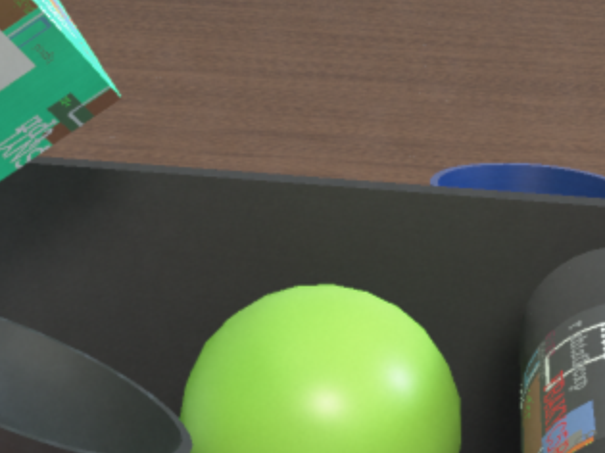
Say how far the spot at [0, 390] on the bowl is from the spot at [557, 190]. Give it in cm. The Euclidean distance from the spot at [0, 390] on the bowl to the spot at [557, 190] measures 32 centimetres.
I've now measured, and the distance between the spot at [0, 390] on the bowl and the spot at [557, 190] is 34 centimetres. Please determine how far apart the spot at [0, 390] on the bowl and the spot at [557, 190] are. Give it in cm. In the real scene, the spot at [0, 390] on the bowl and the spot at [557, 190] are separated by 34 centimetres, point to point.
